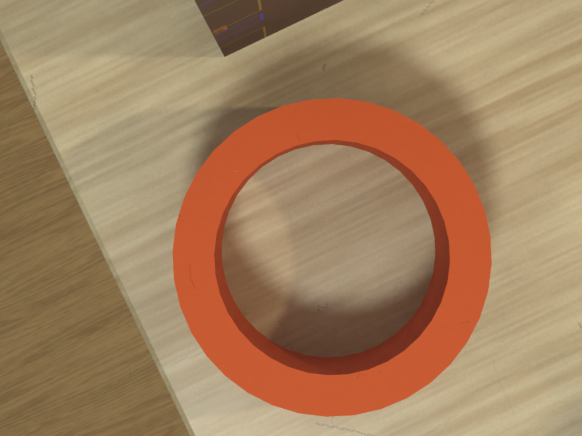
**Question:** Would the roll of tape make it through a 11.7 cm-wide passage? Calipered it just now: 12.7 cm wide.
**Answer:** No.

